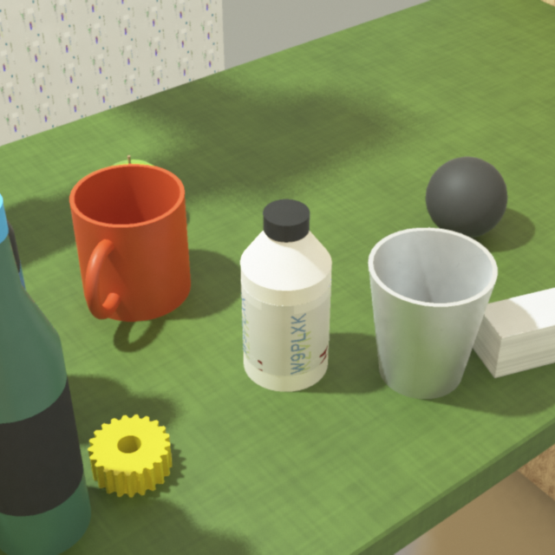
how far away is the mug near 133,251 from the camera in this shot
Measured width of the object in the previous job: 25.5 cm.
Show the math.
True size ~ 7.9 cm
Edges: (77, 247), (187, 238)
Size in pixels = sqrt((187 - 77)**2 + (247 - 238)**2) = 110 px
Focal length ~ 1030 px
Distance = focal length * true size / size in pixels = 1030 * 7.9 / 110 = 74.0 cm
